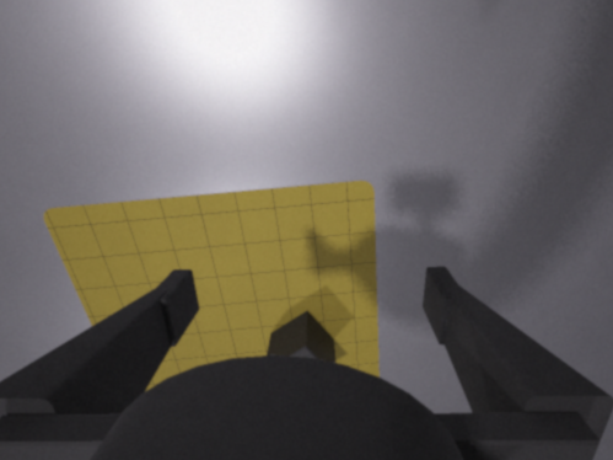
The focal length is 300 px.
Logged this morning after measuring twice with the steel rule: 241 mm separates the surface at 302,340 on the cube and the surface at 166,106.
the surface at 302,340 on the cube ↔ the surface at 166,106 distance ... 241 mm
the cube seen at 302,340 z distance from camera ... 296 mm
